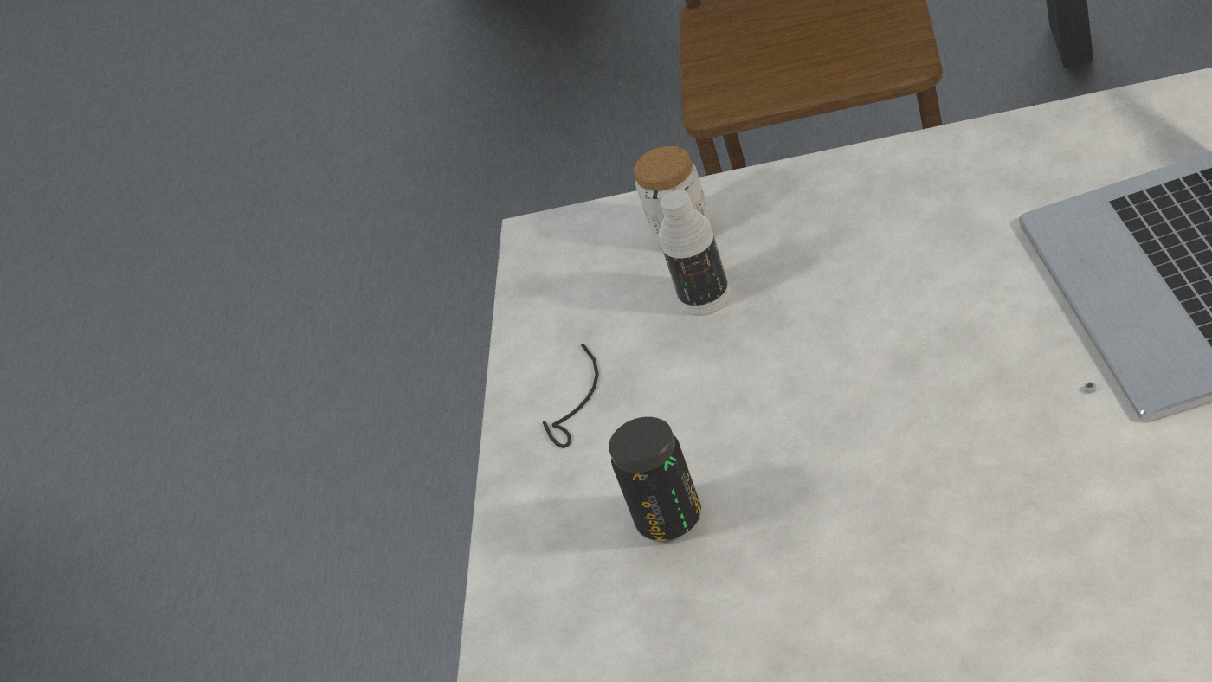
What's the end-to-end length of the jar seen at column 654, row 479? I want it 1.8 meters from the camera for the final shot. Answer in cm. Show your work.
Depth ≈ 156.2 cm
Endpoints: (633, 420), (676, 538)
Apparent span = √((676 - 633)² + (538 - 420)²) = 126 px
Focal length ≈ 1730 px
Real span = depth × apparent span / focal length = 156.2 × 126 / 1730 = 11.4 cm
